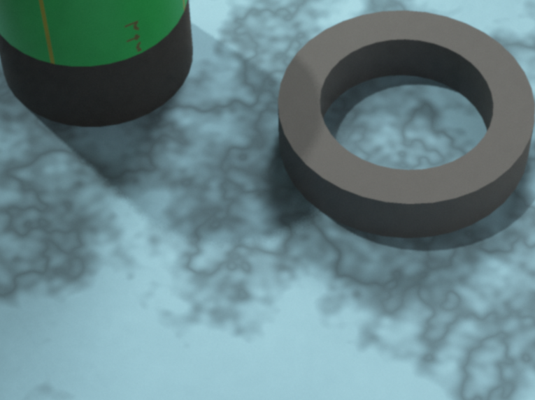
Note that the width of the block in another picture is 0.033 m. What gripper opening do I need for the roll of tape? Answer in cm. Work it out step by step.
Depth ≈ 67.9 cm
Endpoints: (278, 124), (533, 124)
Apparent size = 533 - 278 = 255 px
Focal length ≈ 1570 px
Actual size = depth · apparent size / focal length = 67.9 · 255 / 1570 = 11.0 cm
